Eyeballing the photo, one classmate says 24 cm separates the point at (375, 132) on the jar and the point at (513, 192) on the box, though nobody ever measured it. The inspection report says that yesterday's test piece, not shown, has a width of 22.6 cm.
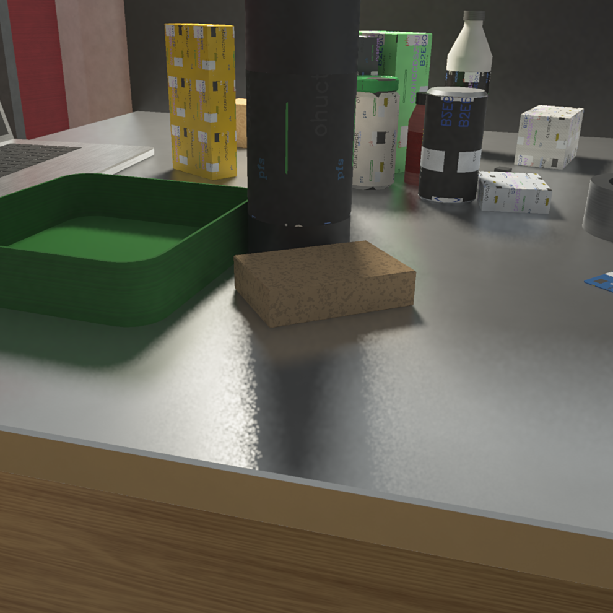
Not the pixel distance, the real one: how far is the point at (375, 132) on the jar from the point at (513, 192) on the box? approximately 17.4 cm
